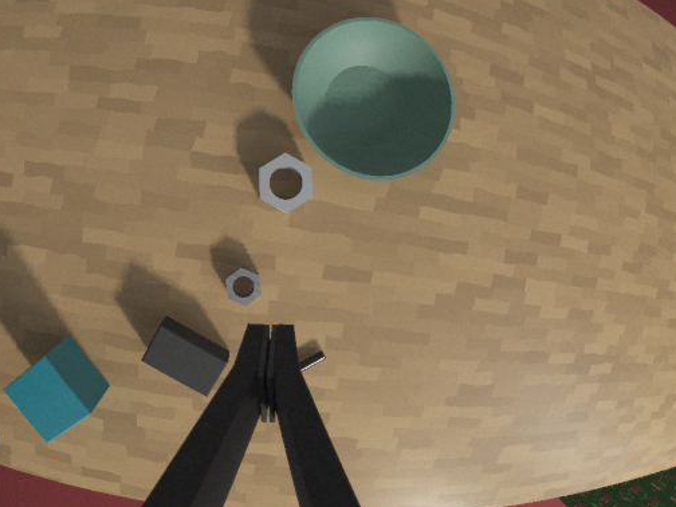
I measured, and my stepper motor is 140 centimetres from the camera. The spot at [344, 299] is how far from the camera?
The camera is 35.3 centimetres from the spot at [344, 299].
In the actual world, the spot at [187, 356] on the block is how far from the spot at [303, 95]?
It comes to 21.2 centimetres.
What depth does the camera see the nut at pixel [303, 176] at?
31.4 centimetres from the camera.
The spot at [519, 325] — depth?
Around 39.3 centimetres.
